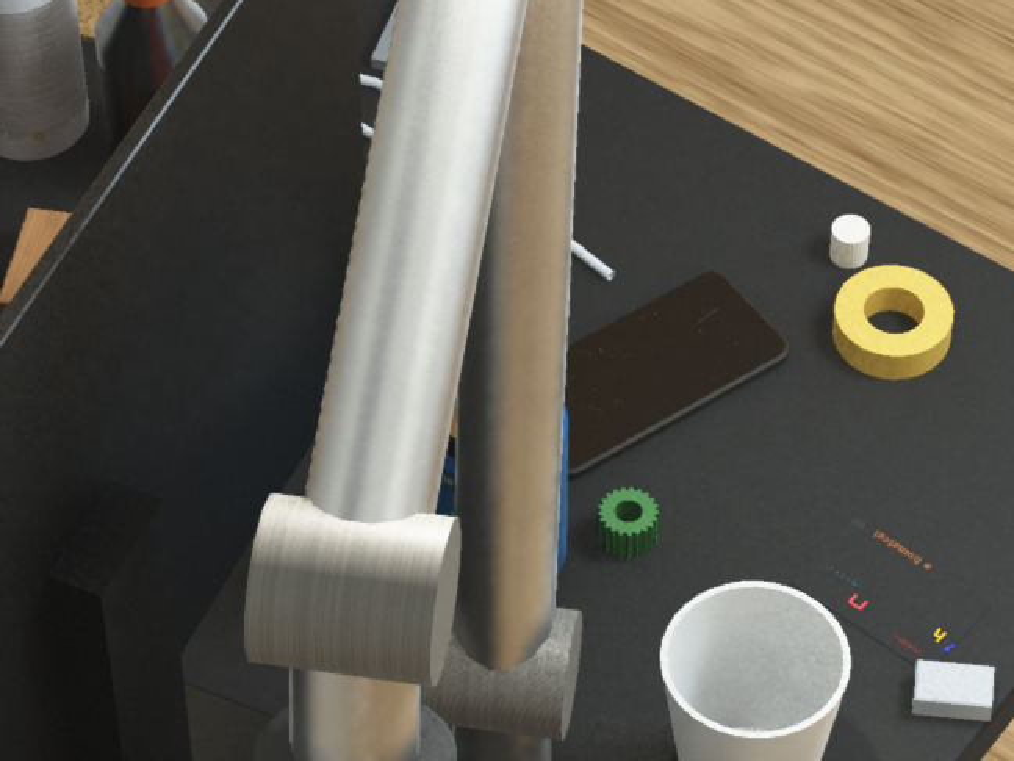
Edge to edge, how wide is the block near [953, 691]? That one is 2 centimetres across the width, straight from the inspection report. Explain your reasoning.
Physical size: about 2.0 cm (from the question)
Answer: 2.0 cm
